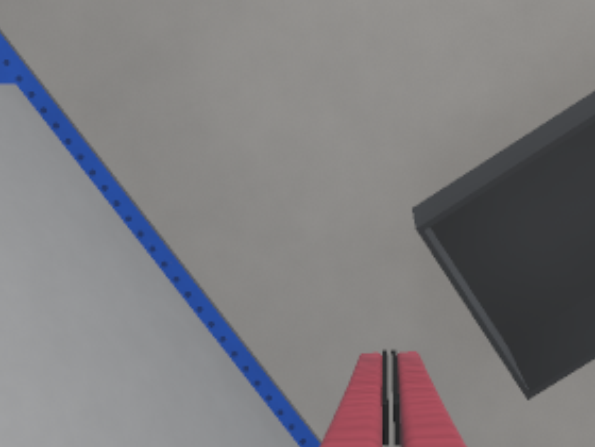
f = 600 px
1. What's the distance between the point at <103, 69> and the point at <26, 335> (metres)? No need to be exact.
0.55 m
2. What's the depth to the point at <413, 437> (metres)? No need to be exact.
0.09 m
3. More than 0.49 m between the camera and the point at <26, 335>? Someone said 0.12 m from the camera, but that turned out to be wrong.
yes
